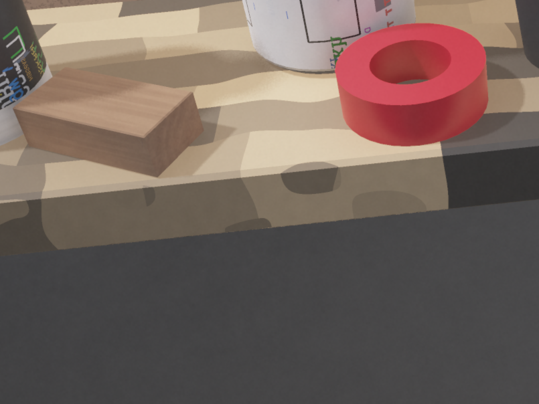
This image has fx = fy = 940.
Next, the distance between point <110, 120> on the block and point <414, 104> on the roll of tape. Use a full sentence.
Measured point to point, point <110, 120> on the block and point <414, 104> on the roll of tape are 11.4 centimeters apart.
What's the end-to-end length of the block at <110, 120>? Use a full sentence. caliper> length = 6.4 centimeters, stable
The true length of the block at <110, 120>, not its pixel size, is 6.4 centimeters.
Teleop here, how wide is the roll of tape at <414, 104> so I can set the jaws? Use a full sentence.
The roll of tape at <414, 104> has a width of 5.1 centimeters.
